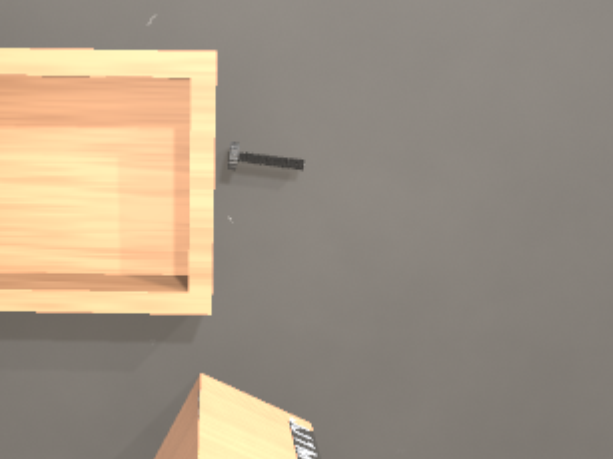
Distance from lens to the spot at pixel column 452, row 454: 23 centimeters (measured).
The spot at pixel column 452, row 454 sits 23 centimeters from the camera.
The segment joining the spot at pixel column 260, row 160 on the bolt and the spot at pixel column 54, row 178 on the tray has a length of 6 centimeters.
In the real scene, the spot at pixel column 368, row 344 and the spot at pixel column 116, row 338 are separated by 9 centimeters, point to point.
